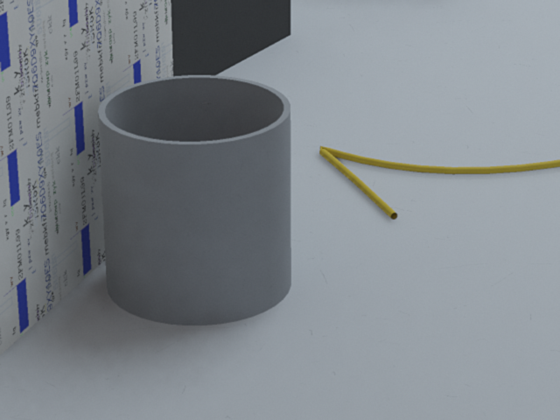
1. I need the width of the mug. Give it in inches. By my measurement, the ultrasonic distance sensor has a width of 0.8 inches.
Roughly 3.3 inches.
